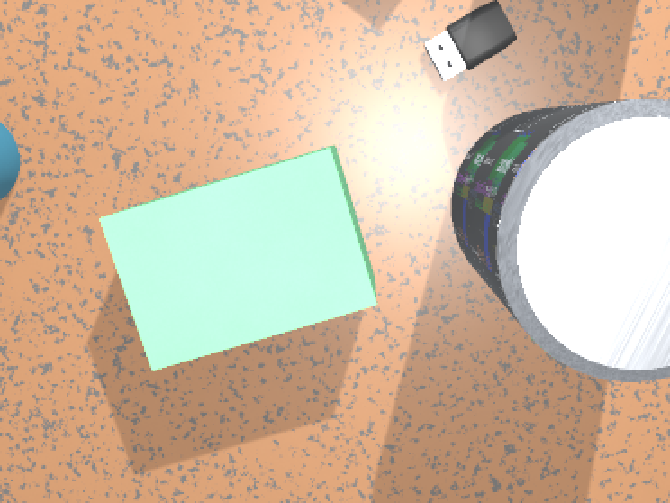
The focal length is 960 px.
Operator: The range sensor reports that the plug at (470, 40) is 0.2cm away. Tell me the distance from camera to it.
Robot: Roughly 32.3cm. The 0.2cm figure must have the wrong number or unit.
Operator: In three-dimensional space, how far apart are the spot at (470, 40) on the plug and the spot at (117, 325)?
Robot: Approx. 15.9cm
